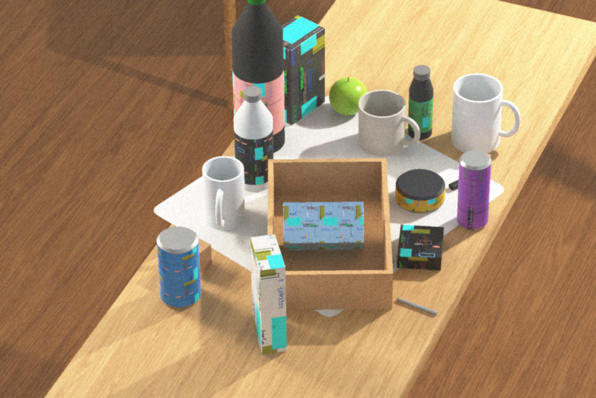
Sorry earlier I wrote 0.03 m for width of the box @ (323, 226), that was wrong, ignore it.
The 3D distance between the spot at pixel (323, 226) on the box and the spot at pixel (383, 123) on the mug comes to 0.3 m.
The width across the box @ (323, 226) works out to 0.08 m.
